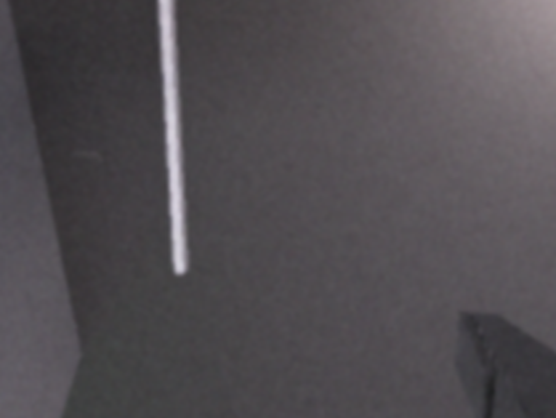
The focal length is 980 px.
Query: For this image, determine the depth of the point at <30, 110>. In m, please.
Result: roughly 0.21 metres
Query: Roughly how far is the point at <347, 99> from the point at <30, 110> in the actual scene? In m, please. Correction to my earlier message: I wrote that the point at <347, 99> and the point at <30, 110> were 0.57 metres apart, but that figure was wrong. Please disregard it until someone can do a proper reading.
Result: roughly 0.07 metres
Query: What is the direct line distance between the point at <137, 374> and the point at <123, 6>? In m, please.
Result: roughly 0.09 metres
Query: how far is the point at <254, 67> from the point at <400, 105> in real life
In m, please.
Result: roughly 0.03 metres
